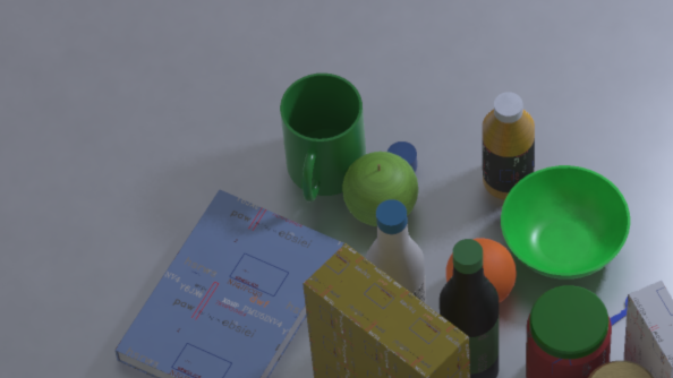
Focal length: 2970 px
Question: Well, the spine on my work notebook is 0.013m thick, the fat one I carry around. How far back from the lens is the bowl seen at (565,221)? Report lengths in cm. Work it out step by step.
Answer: Physical span: about 13.5 cm
Edge pixels: (501, 222), (629, 222)
Apparent span = 629 - 501 = 128 px
Depth = focal length * physical span / apparent span = 2970 * 13.5 / 128 = 313.2 cm
